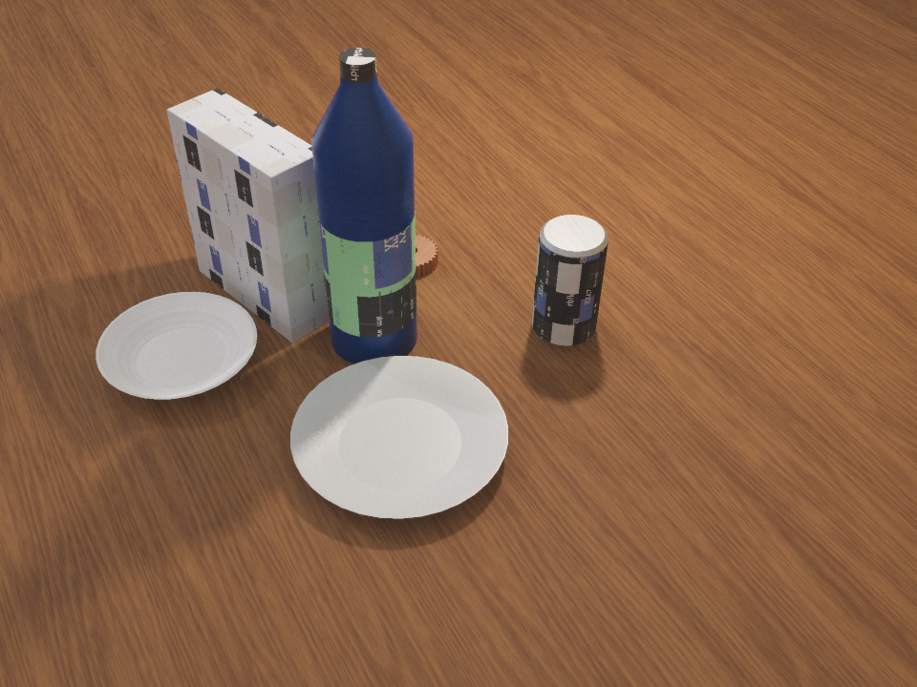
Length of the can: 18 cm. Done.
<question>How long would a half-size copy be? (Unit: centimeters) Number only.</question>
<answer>9</answer>
